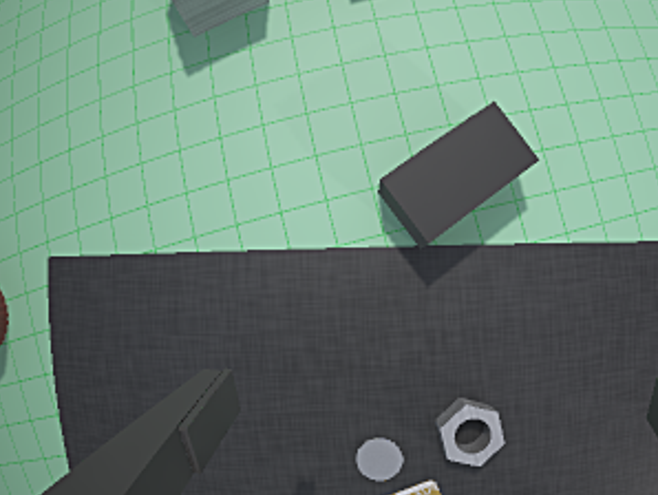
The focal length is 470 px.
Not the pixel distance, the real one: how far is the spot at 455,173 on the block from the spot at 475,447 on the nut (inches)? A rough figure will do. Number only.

5

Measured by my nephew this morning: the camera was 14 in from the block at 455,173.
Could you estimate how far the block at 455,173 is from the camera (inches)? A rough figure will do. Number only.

14

